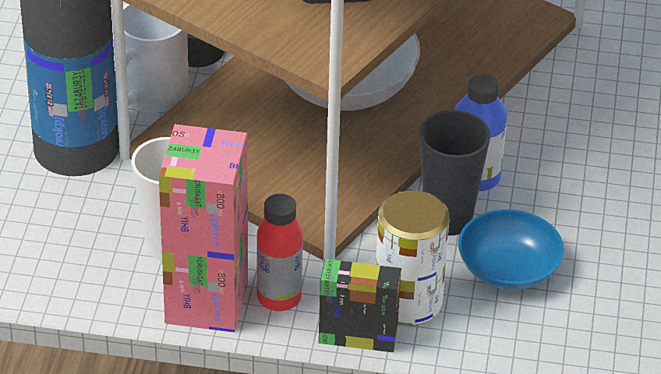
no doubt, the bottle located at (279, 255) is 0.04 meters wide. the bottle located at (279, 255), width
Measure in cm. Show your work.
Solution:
Actual size: about 4.0 cm, as given
So the width is 4.0 cm.
